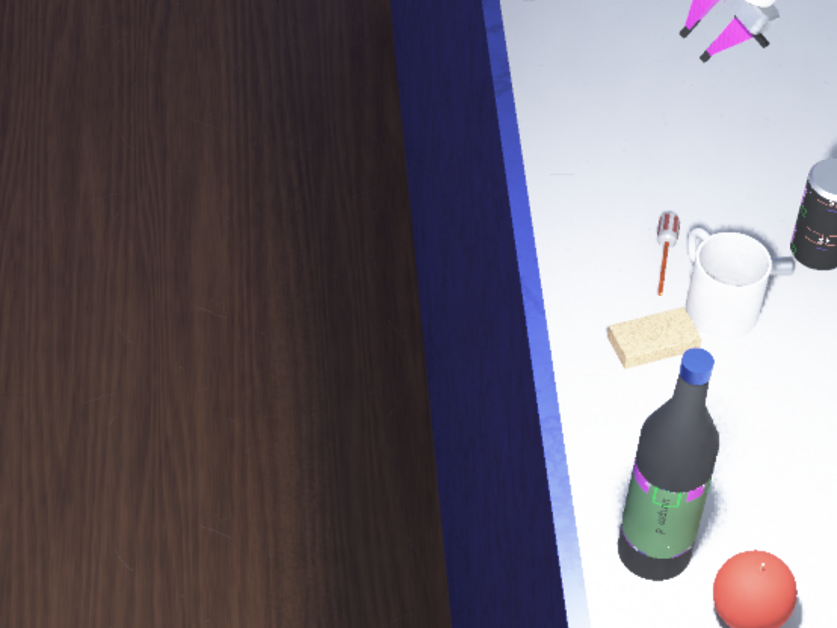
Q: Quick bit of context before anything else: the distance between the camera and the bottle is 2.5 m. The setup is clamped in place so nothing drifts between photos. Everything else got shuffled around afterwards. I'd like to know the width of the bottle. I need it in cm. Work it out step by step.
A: Depth = 250.0 cm (as stated)
Opposite edges: (636, 456), (712, 472)
Apparent size = √((712 - 636)² + (472 - 456)²) = 78 px
Focal length ≈ 2170 px
True size = depth · apparent size / focal length = 250.0 · 78 / 2170 = 9.0 cm
